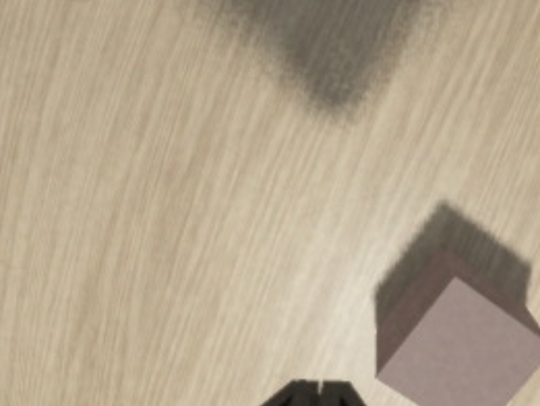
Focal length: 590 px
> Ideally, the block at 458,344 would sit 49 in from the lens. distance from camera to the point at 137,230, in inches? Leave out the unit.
10
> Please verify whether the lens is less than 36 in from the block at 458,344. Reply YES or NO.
YES
